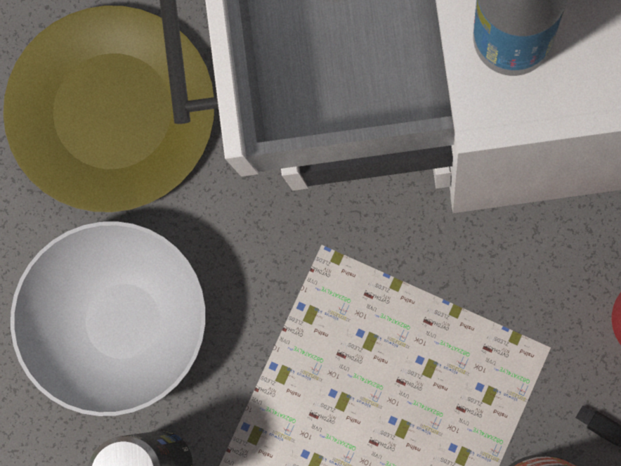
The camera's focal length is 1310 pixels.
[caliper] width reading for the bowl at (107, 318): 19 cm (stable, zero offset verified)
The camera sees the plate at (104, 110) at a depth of 139 cm.
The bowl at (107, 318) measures 19 cm across.
